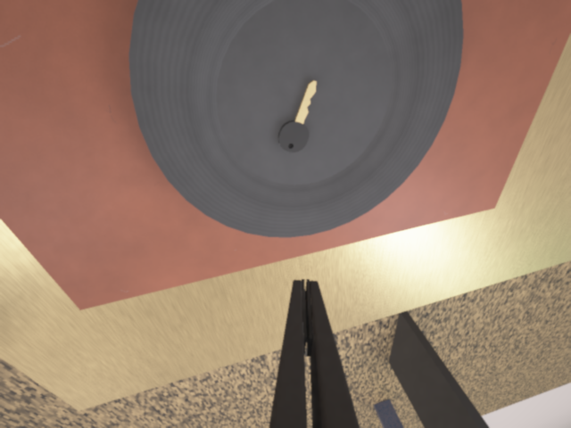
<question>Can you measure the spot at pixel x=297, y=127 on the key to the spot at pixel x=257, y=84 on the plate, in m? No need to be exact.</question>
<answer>0.04 m or so.</answer>
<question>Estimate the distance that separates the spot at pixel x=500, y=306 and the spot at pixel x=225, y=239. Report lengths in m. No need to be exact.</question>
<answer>They're about 2.34 m apart.</answer>
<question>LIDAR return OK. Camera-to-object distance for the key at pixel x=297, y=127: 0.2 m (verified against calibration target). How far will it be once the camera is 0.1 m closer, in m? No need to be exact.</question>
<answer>That would be 0.1 m.</answer>
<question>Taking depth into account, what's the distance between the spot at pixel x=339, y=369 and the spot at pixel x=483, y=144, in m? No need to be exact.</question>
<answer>0.27 m</answer>
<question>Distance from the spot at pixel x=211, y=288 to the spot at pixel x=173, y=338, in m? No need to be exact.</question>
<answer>I get 0.09 m.</answer>
